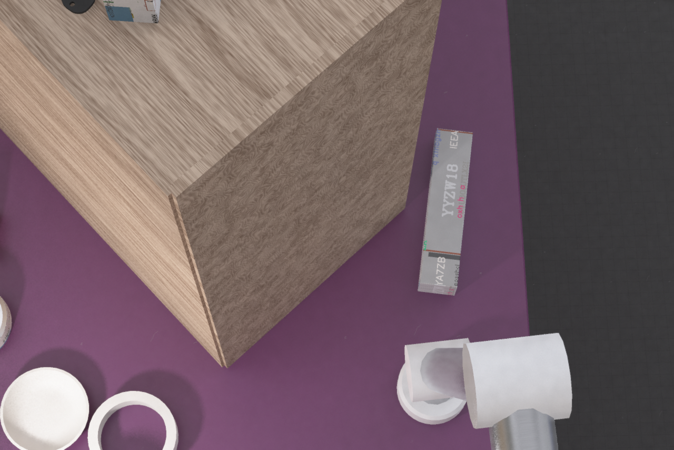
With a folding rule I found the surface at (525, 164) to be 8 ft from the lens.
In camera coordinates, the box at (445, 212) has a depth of 5.1 ft.
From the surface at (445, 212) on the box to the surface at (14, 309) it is 1.6 ft.
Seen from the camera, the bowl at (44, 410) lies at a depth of 5 ft.
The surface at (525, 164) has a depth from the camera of 8 ft.
